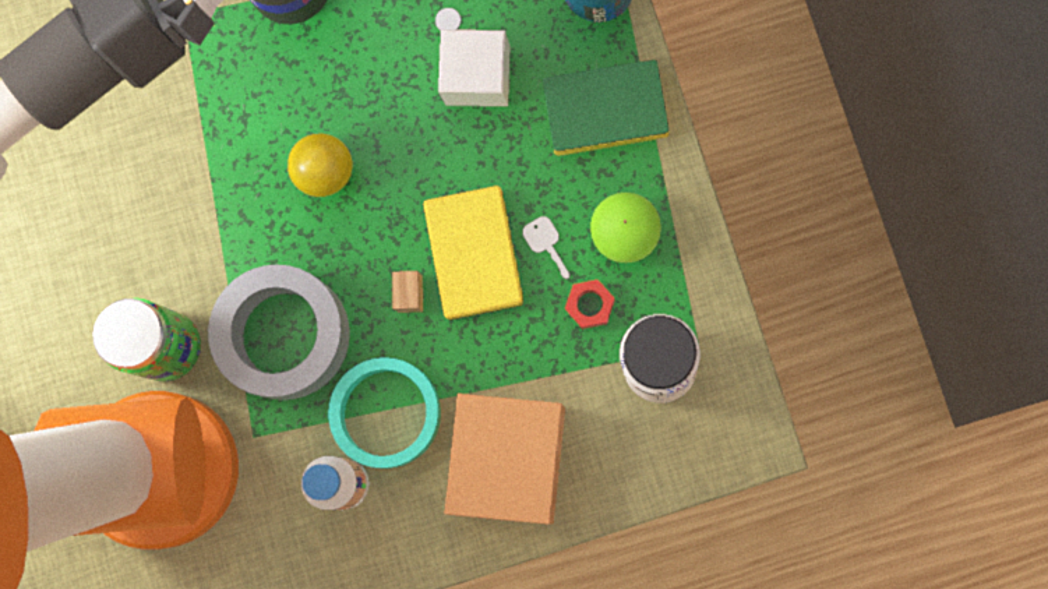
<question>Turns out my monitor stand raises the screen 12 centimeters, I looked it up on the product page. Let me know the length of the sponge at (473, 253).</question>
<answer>11 centimeters.</answer>
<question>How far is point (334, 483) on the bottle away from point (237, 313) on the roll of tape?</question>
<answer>19 centimeters.</answer>
